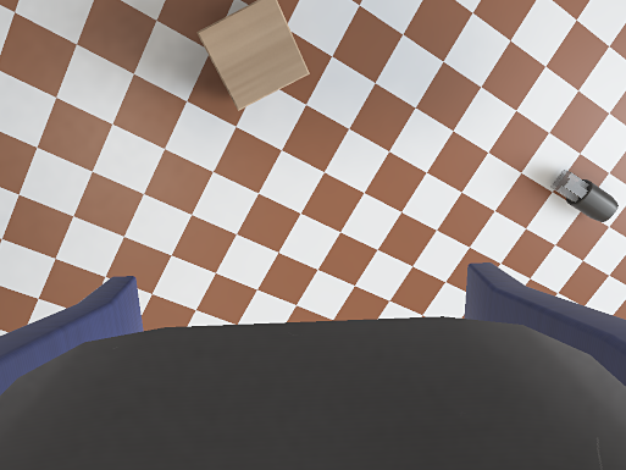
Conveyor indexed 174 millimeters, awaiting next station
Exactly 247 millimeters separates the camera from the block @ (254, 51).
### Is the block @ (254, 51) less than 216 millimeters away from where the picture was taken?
no

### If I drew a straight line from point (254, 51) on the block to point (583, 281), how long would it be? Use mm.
Straight line: 331 millimeters.

